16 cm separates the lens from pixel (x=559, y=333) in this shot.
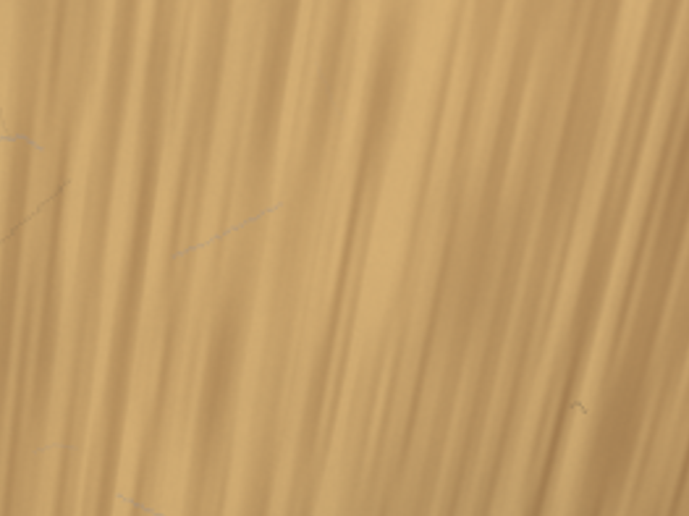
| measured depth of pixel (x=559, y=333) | 16 cm |
